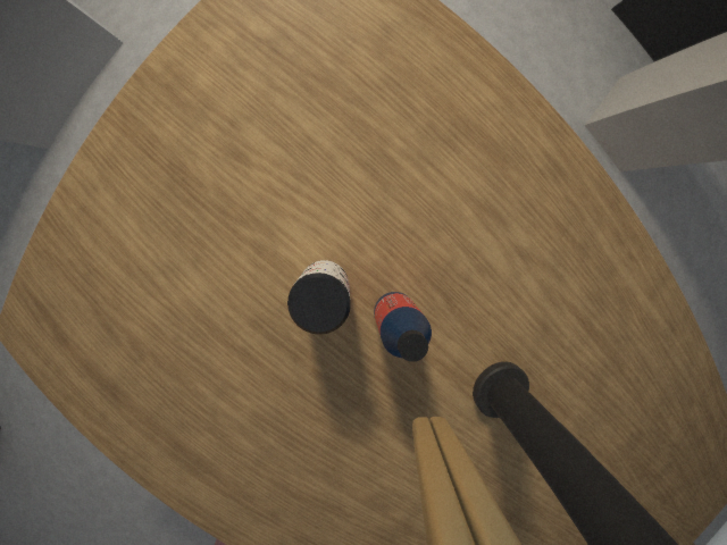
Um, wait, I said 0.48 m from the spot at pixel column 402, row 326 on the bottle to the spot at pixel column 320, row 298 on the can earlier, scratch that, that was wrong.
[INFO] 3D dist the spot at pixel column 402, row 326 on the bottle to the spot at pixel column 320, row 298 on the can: 0.09 m.
